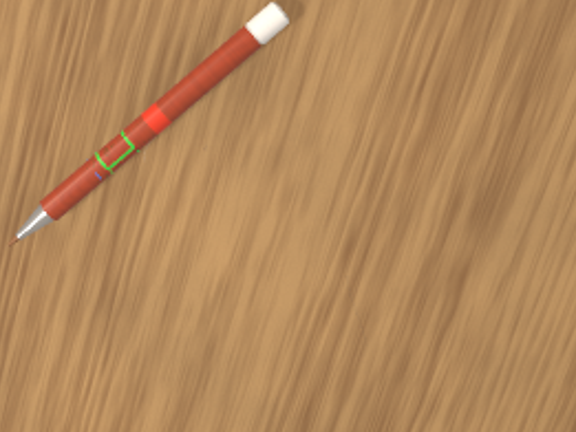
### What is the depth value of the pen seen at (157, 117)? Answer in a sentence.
It's about 31 cm away.

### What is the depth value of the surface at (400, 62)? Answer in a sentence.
It's about 32.9 cm away.

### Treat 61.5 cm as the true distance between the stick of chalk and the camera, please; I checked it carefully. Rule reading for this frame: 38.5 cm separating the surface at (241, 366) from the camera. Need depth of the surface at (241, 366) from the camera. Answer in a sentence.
I'll go with the given 38.5 cm.

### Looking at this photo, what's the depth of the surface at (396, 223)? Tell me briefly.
Depth: 37.4 cm.

